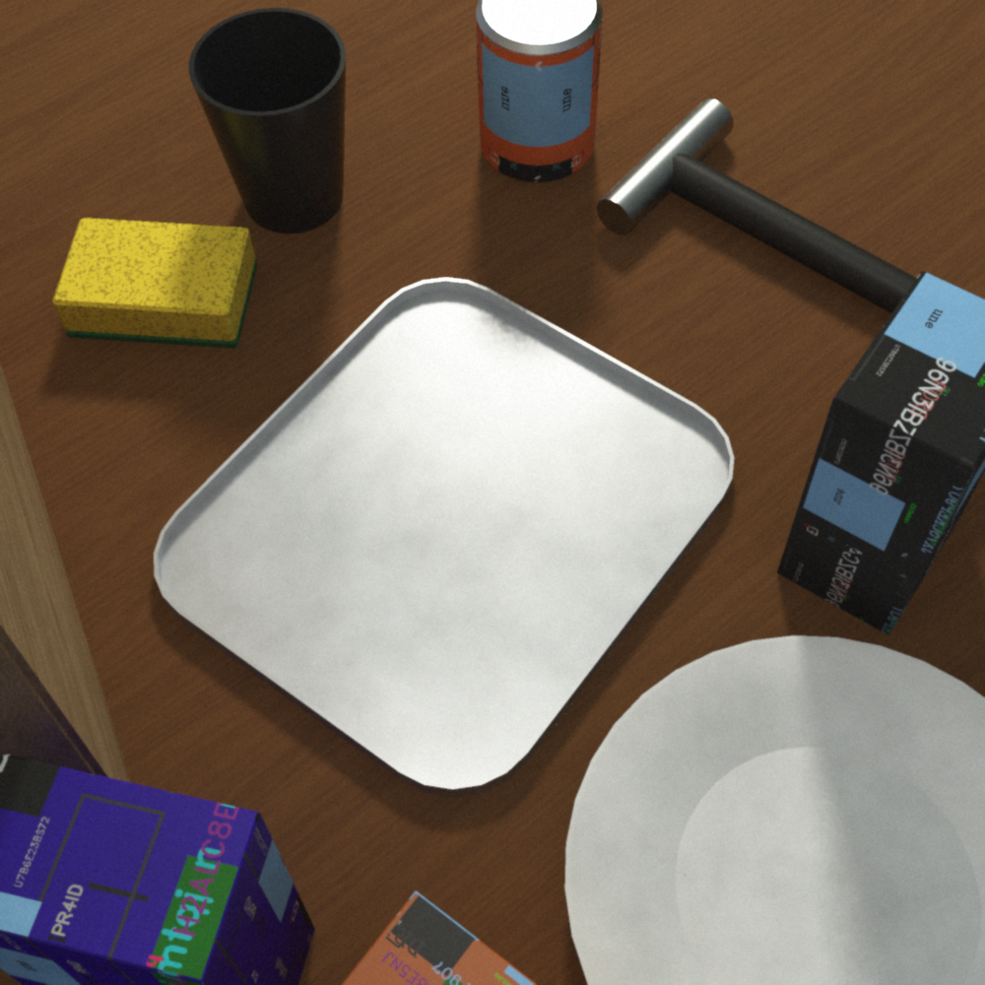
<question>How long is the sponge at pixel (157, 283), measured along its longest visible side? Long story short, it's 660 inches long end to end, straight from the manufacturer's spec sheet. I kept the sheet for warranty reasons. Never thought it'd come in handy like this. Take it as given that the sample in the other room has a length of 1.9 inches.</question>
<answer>660 inches can't be right. It looks like about 4.3 inches.</answer>
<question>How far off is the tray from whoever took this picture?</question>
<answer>29.5 inches</answer>
